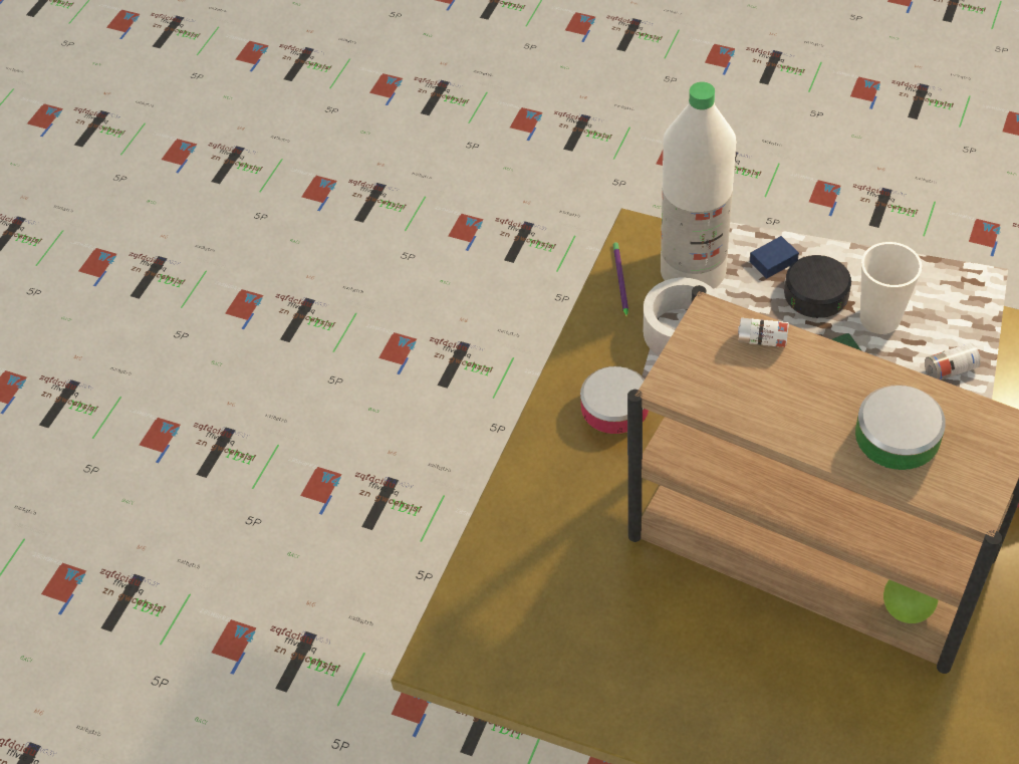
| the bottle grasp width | 8 cm. |
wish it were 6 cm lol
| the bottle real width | 8 cm. |
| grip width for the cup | 6 cm. |
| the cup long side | 12 cm. |
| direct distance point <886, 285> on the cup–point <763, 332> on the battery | 35 cm. |
